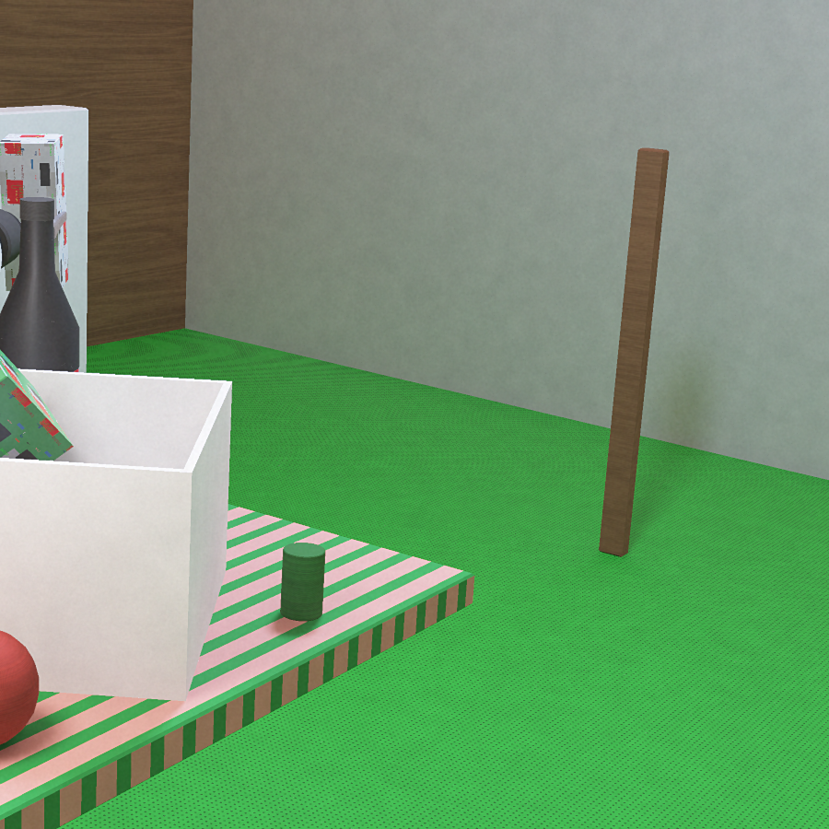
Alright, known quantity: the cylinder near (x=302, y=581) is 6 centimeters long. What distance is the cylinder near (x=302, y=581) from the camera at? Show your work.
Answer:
True size = 6.0 cm (your figure)
Opposite edges: (300, 620), (304, 543)
Size in pixels = sqrt((304 - 300)**2 + (620 - 543)**2) = 77 px
Focal length ~ 1610 px
Depth = focal length * true size / size in pixels = 1610 * 6.0 / 77 = 125.5 cm
